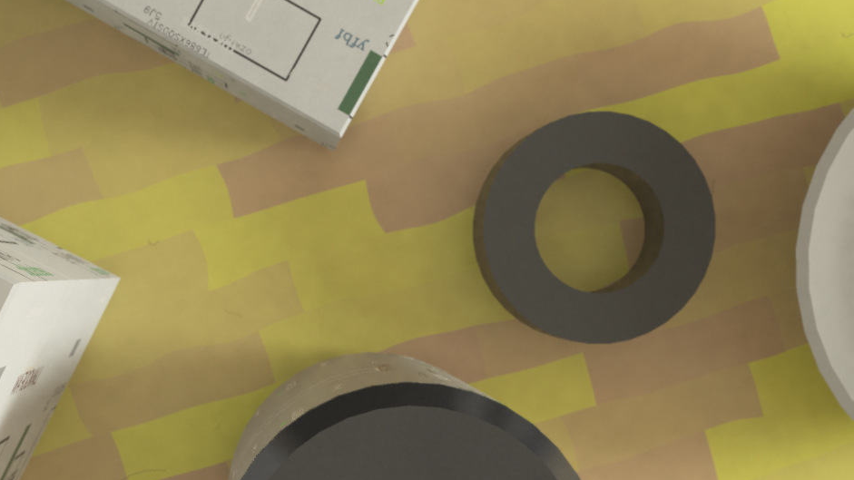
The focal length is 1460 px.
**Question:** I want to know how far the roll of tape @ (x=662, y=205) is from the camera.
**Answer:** Seen from the camera, the roll of tape @ (x=662, y=205) lies at a depth of 35.9 centimetres.

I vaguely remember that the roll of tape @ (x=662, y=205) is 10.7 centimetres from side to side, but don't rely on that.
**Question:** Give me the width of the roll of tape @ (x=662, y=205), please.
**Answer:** Edge to edge, the roll of tape @ (x=662, y=205) spans 5.9 centimetres.

